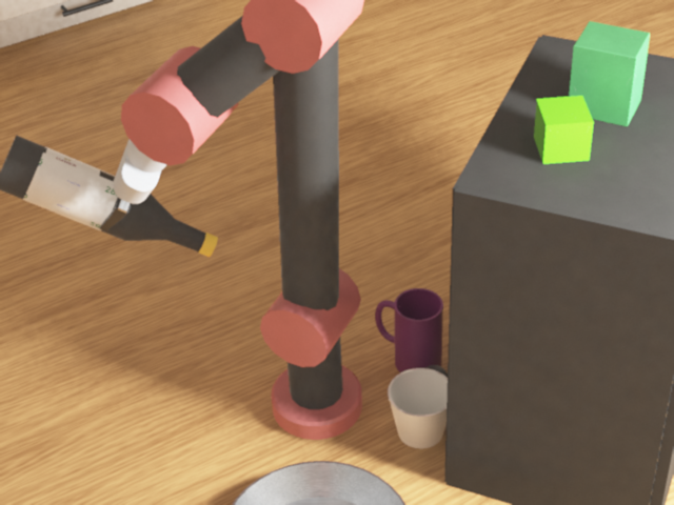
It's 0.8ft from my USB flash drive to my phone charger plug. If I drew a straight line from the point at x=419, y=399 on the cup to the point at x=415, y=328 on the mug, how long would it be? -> approximately 0.3ft
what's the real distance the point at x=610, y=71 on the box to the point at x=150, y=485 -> approximately 2.6ft
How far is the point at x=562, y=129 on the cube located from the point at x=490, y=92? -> approximately 3.4ft
